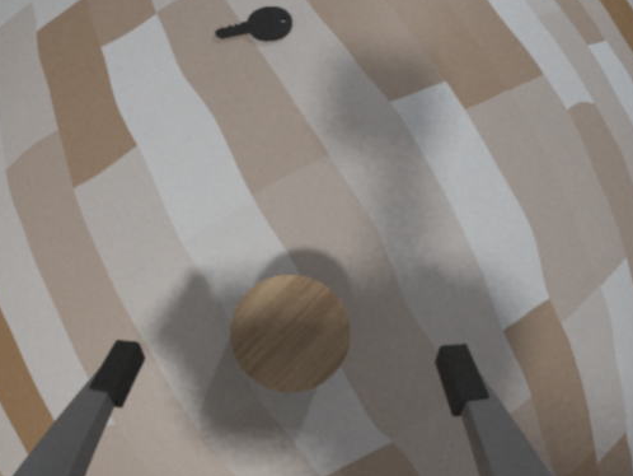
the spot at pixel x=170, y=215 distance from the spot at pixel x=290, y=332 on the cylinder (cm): 8.2
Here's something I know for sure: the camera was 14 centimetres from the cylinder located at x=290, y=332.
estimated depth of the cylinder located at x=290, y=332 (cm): 14
